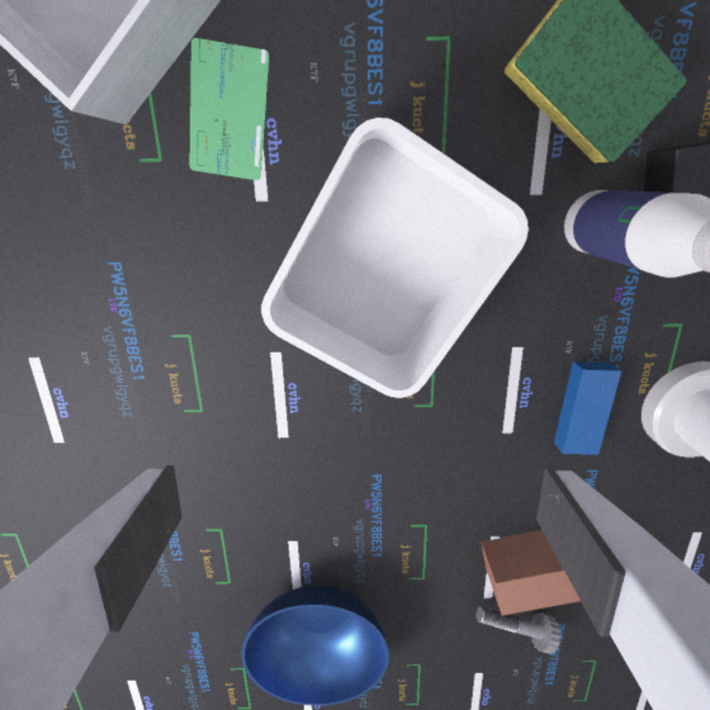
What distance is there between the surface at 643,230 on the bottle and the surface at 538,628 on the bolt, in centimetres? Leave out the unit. 44.1
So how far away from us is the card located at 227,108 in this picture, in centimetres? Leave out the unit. 32.7
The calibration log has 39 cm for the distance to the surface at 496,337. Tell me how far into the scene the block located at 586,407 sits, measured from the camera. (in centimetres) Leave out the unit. 39.5
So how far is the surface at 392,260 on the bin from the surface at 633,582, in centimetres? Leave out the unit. 31.9
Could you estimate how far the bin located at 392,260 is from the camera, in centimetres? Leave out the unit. 36.2
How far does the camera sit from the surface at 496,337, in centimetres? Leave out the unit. 39
